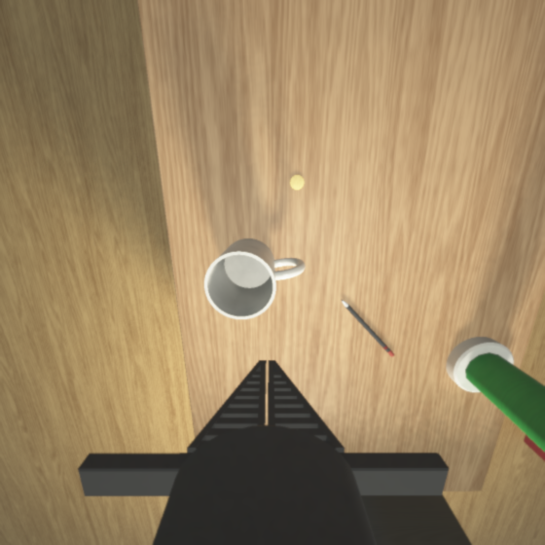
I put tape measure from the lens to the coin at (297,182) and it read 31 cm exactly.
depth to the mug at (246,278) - 34.4 cm.
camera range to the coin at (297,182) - 31 cm.
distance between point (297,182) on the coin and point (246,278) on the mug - 14.6 cm.
